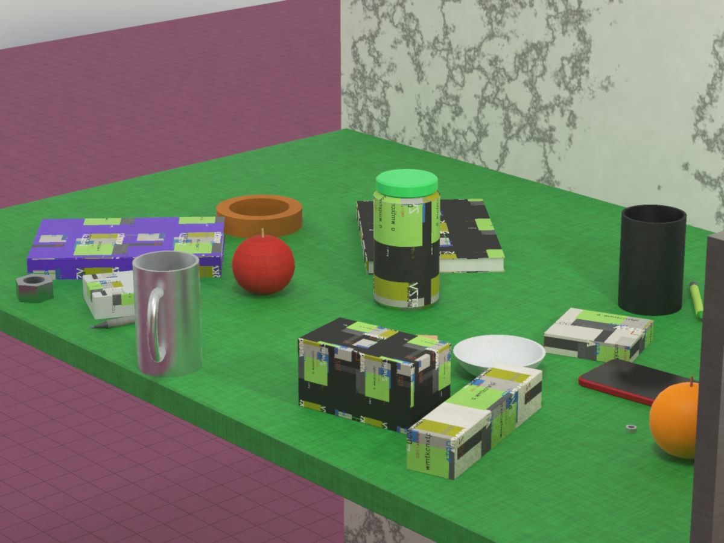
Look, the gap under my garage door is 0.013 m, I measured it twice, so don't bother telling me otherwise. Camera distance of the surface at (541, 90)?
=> 2.57 m
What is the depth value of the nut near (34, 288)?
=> 2.16 m
